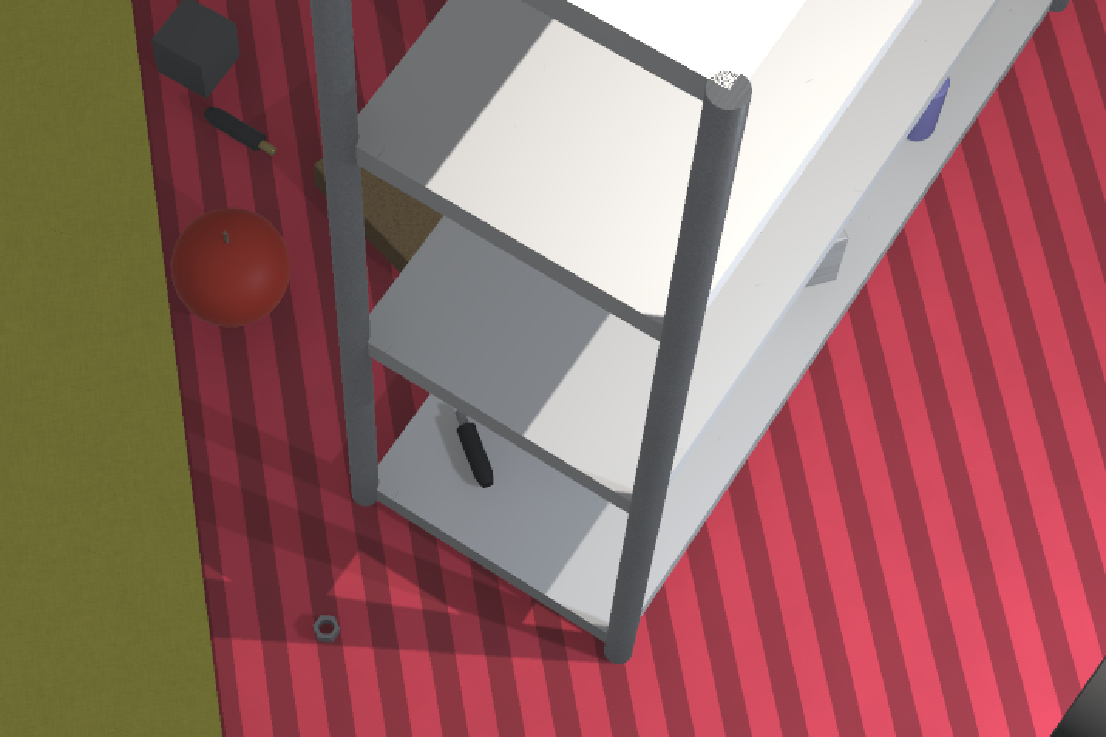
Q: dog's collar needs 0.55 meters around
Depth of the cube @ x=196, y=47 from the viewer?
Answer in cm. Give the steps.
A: Real span ≈ 4.8 cm
Opposite edges: (160, 27), (230, 66)
Span in the image = sqrt((230 - 160)^2 + (66 - 27)^2) = 80 px
Focal length ≈ 2540 px
Depth = focal length * real span / span in the image = 2540 * 4.8 / 80 = 152.4 cm
